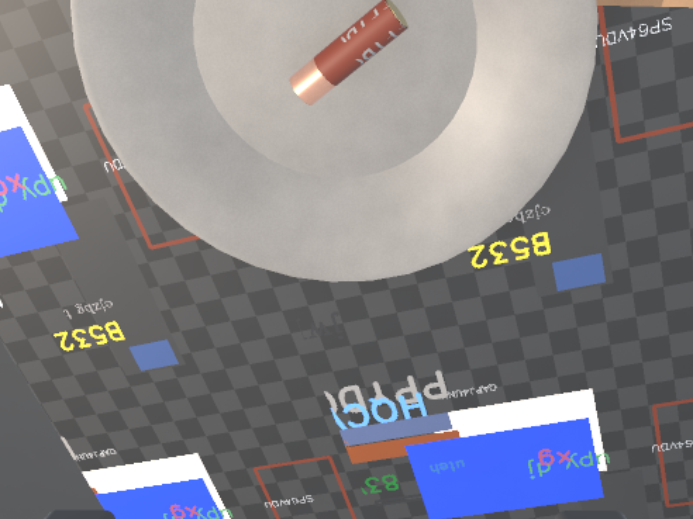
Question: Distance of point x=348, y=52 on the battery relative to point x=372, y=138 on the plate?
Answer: Around 4.3 centimeters, point to point.

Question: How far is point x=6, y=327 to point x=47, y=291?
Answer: Approximately 3.5 centimeters.

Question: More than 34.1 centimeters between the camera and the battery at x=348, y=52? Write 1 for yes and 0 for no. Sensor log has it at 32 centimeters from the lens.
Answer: 0

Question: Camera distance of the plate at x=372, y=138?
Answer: 35.2 centimeters from the camera.

